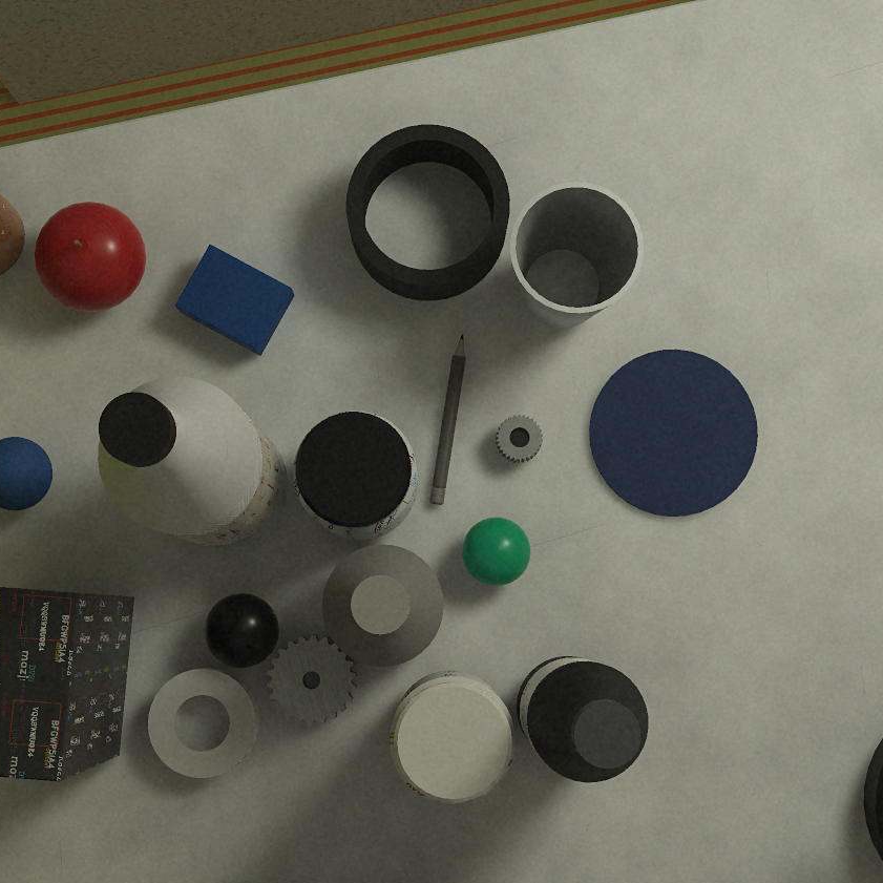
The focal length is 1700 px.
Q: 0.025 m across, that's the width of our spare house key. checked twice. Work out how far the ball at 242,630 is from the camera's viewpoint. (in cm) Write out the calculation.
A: Real size: about 4.2 cm
Opposite edges: (204, 630), (278, 630)
Size in pixels = 278 - 204 = 74 px
Depth = focal length * real size / size in pixels = 1700 * 4.2 / 74 = 96.5 cm
